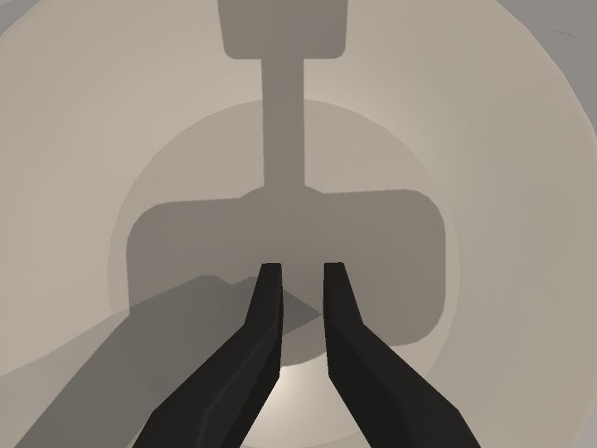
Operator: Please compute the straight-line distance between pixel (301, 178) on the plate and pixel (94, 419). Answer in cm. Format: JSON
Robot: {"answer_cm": 11}
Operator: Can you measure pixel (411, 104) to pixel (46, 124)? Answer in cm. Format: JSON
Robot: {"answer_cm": 12}
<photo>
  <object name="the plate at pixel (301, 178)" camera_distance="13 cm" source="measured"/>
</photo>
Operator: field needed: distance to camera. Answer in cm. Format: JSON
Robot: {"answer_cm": 13}
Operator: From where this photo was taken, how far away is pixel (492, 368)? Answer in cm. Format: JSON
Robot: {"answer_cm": 13}
